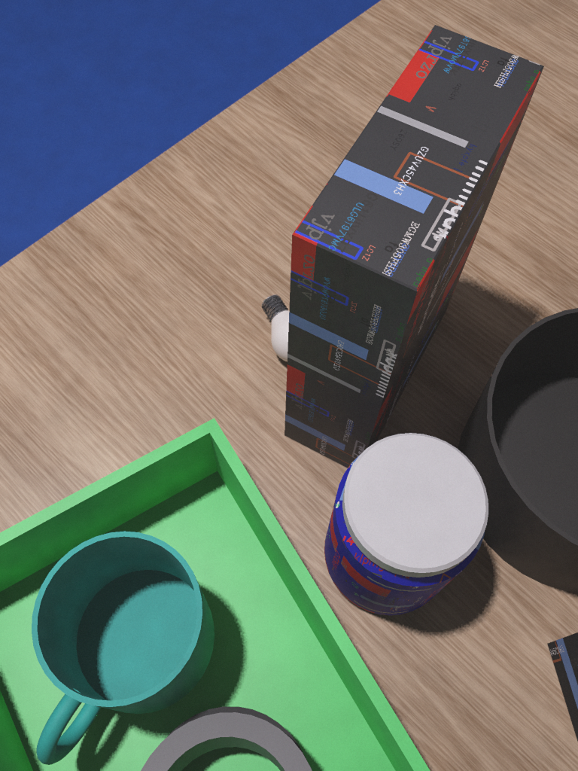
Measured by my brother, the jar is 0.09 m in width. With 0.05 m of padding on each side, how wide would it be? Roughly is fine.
0.19 m
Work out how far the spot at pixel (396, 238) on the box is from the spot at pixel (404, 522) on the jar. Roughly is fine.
approx. 0.17 m
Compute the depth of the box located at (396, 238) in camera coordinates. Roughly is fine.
approx. 0.36 m
